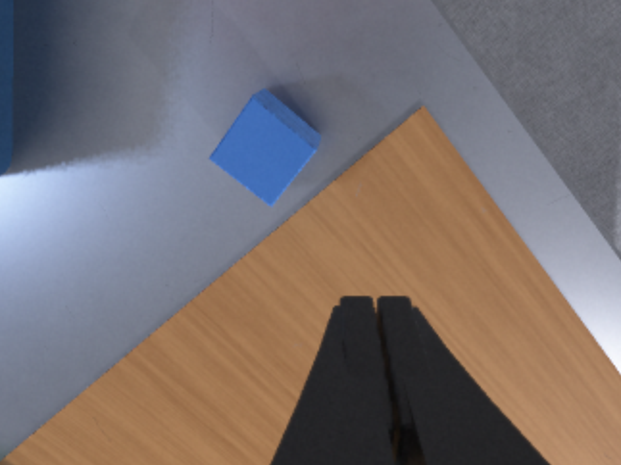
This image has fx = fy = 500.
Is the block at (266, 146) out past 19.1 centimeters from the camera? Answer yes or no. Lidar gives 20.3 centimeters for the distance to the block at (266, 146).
yes
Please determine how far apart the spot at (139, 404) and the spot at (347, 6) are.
24 centimeters
